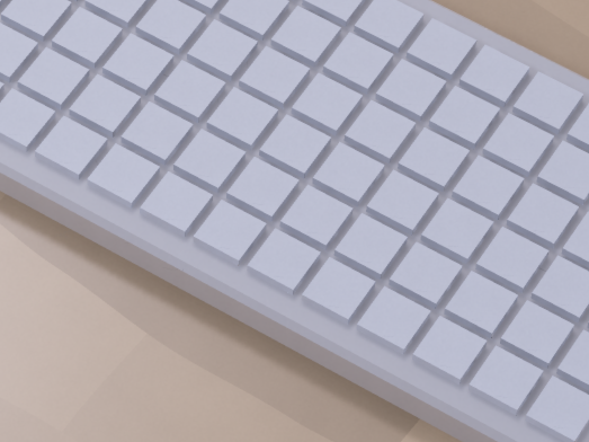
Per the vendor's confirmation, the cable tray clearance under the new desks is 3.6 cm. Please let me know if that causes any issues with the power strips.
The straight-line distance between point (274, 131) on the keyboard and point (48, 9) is 8.4 cm.
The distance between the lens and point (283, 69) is 106 cm.
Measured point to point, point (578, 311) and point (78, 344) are 14.9 cm apart.
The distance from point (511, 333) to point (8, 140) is 16.5 cm.
